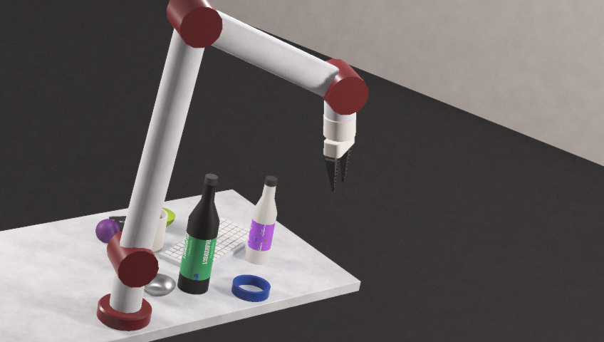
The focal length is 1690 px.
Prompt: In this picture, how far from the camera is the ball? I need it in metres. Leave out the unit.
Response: 4.23

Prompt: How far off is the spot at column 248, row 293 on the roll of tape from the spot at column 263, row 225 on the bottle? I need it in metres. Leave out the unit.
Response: 0.22

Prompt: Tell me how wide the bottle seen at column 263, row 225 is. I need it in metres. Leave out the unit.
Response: 0.06

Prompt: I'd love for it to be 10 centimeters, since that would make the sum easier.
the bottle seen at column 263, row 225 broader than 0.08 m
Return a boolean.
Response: False

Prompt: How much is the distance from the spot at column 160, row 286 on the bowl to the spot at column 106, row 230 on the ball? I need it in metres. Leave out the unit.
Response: 0.23

